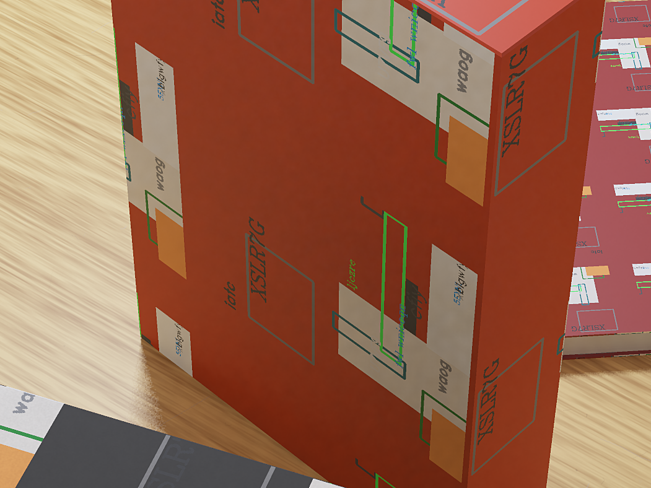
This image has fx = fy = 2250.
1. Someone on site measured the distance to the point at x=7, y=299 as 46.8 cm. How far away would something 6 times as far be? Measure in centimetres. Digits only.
280.8
